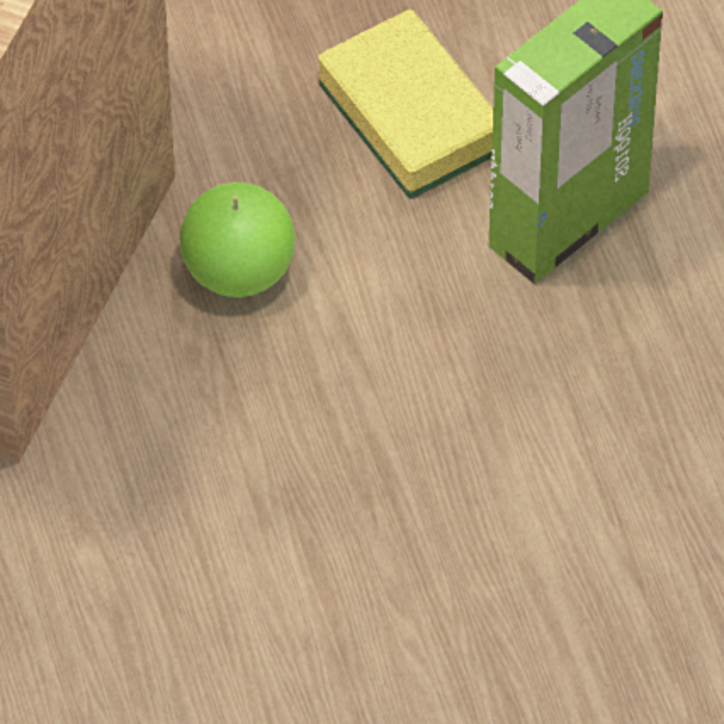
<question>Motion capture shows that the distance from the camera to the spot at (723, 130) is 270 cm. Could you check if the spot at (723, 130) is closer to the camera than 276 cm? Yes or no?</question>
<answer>Yes.</answer>
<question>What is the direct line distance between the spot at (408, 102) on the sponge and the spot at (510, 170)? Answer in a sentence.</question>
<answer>The direct distance between the spot at (408, 102) on the sponge and the spot at (510, 170) works out to 12 cm.</answer>
